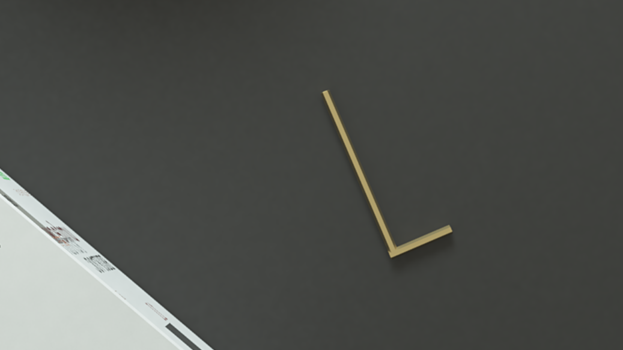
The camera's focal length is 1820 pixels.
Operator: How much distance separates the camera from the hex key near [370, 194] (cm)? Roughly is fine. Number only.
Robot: 67
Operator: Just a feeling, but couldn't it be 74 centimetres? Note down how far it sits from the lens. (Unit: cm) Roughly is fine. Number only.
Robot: 67
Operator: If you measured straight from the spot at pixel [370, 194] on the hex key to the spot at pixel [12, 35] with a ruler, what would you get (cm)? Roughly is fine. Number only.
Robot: 15
